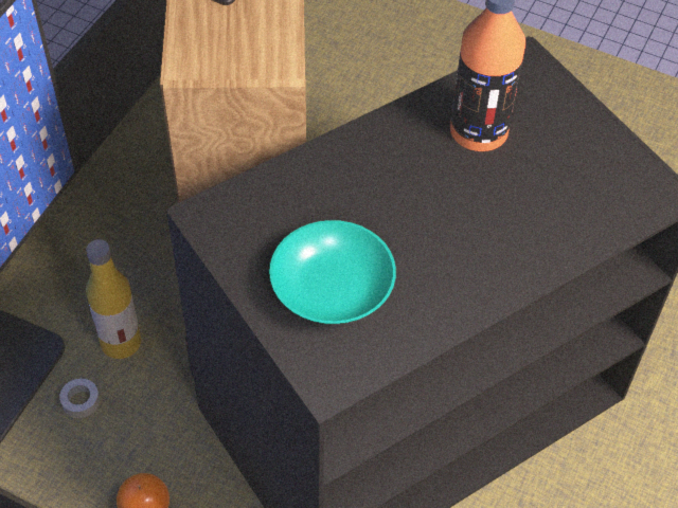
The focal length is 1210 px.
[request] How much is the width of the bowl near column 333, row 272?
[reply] 0.13 metres
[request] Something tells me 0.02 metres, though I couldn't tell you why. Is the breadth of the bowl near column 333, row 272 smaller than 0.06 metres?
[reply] no
